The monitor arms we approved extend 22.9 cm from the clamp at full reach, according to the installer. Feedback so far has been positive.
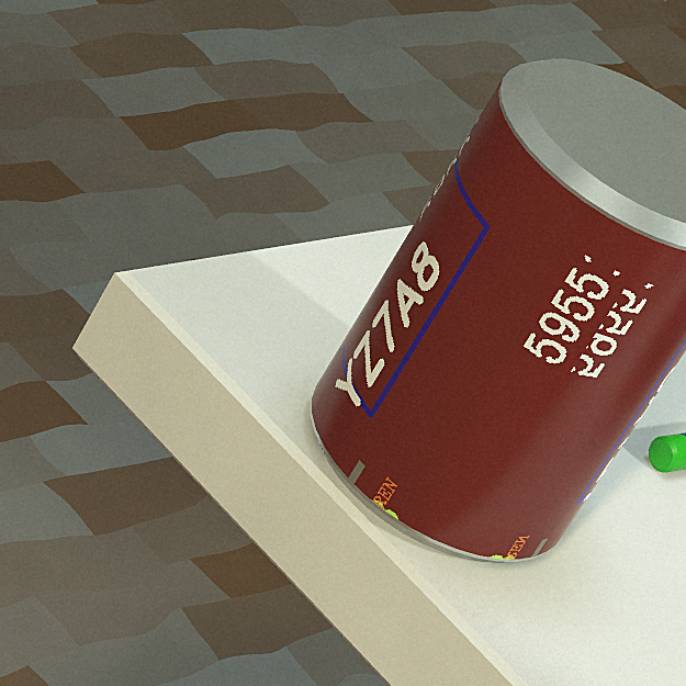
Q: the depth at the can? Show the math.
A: Physical size: about 7.2 cm
Edge pixels: (409, 232), (654, 395)
Size in the image = sqrt((654 - 409)^2 + (395 - 232)^2) = 294 px
Focal length: about 3410 px
Distance = focal length * physical size / size in the image = 3410 * 7.2 / 294 = 83.5 cm
